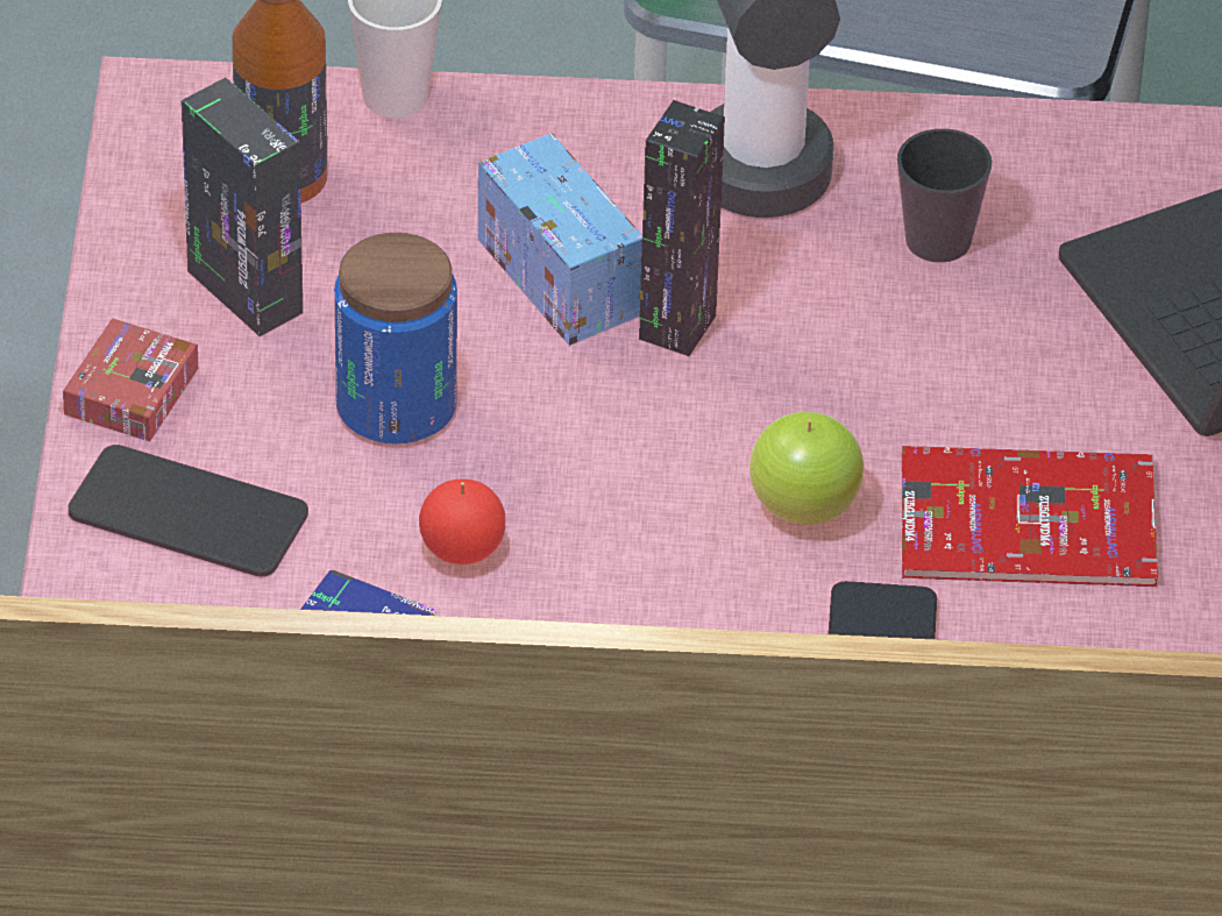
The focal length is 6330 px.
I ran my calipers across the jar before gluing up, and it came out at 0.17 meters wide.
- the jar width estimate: 0.17 meters
